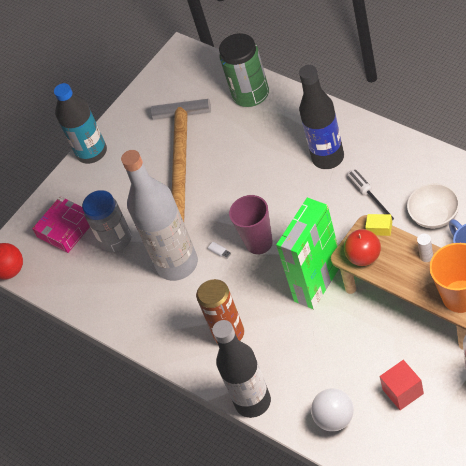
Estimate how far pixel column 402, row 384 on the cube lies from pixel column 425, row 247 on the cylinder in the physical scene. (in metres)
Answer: 0.22 m
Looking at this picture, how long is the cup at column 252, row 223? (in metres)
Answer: 0.11 m
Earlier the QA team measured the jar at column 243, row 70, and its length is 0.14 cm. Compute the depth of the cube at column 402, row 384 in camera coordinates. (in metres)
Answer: 1.99 m
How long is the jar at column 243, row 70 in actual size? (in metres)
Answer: About 0.14 m, going by the photo. Is 0.14 cm a typo?
